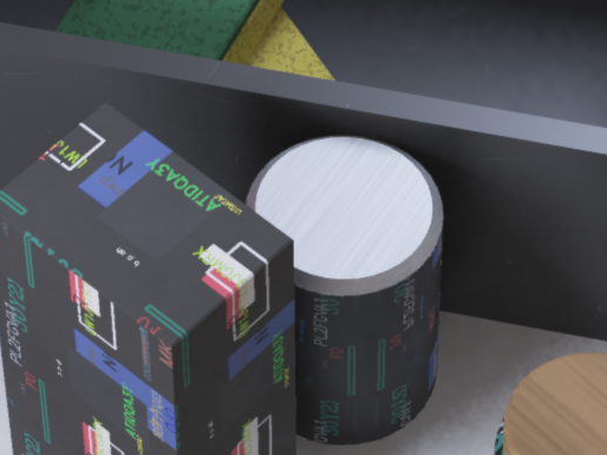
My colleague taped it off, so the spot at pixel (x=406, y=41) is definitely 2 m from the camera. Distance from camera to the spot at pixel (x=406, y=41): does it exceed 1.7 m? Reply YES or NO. YES
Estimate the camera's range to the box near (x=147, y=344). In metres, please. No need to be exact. 1.7 m
